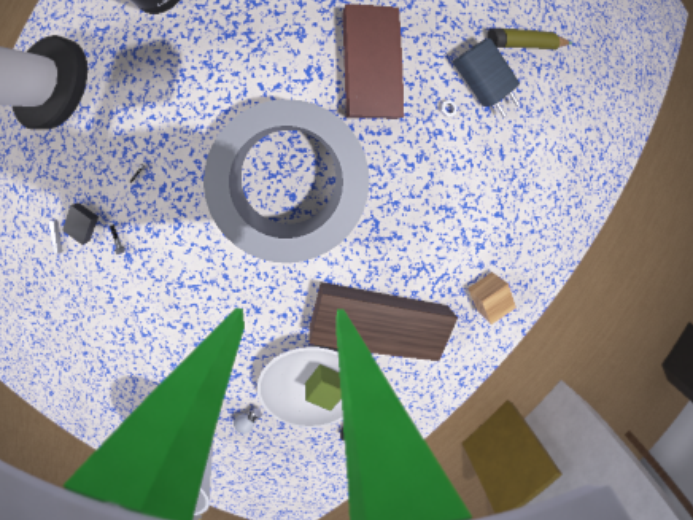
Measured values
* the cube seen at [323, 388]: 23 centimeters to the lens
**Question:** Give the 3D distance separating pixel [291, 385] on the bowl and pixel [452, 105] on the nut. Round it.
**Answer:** 24 centimeters

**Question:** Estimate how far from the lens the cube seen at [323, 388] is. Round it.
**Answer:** 23 centimeters

